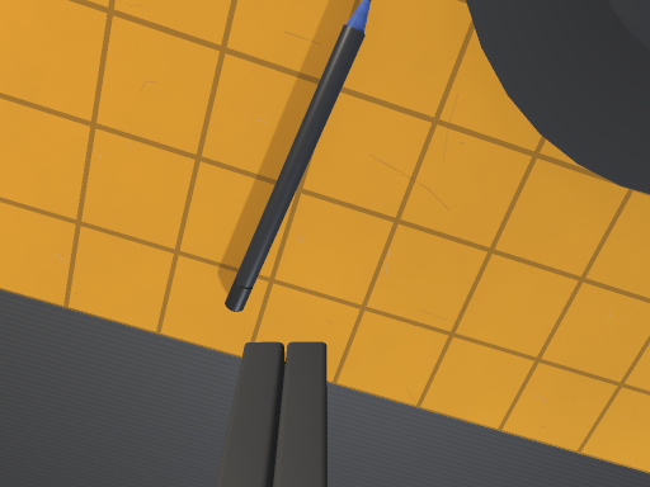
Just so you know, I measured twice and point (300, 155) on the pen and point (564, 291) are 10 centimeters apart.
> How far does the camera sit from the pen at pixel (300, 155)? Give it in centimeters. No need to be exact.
about 14 centimeters
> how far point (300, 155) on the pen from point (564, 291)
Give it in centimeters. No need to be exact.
10 centimeters
